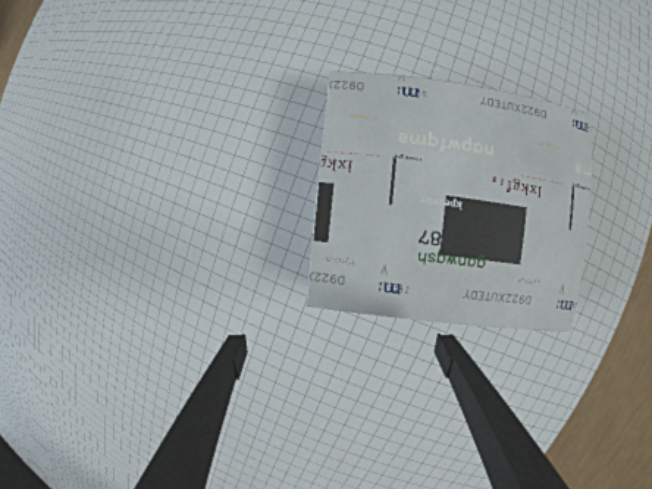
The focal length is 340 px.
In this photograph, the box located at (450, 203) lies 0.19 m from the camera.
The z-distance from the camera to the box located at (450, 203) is 0.19 m.
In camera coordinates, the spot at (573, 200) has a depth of 0.18 m.
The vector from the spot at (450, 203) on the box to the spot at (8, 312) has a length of 0.58 m.
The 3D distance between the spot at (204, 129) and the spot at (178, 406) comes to 0.27 m.
